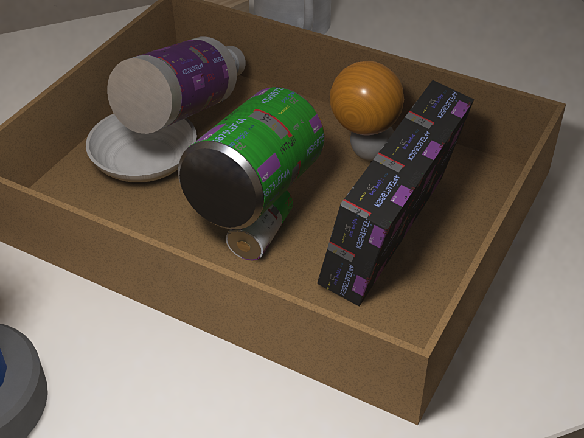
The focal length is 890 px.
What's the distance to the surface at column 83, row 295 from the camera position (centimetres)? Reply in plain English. Approximately 69.7 cm.
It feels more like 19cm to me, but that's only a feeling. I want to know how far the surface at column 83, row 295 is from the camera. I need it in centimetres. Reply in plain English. It's 69.7 cm away.
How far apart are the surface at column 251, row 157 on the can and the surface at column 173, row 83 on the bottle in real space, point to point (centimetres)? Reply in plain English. Around 11.9 cm.
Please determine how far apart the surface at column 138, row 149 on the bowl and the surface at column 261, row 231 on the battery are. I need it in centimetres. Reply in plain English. Straight line: 17.7 cm.
